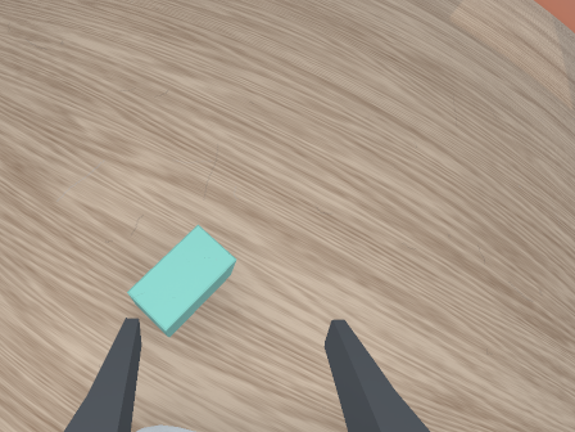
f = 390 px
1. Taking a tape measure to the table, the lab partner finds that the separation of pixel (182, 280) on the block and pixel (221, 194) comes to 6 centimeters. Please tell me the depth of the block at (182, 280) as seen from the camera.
14.5 centimeters
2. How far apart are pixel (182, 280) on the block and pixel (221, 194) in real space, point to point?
6 centimeters
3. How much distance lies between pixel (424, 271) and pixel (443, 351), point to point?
4.4 centimeters
